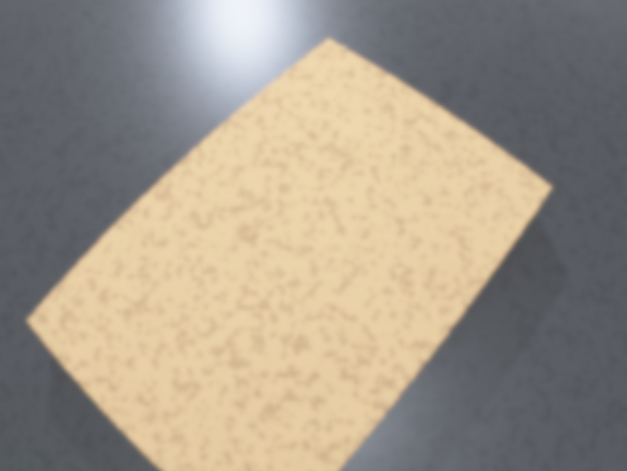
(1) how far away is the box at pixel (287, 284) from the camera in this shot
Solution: 22.8 cm
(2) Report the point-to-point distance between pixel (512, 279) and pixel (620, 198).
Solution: 10.5 cm
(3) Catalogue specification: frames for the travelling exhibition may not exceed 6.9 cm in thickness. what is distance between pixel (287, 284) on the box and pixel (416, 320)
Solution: 6.1 cm
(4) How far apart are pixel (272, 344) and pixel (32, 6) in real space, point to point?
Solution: 37.9 cm
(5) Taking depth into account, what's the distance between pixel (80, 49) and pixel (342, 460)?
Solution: 33.7 cm
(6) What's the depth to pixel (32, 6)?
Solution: 36.9 cm
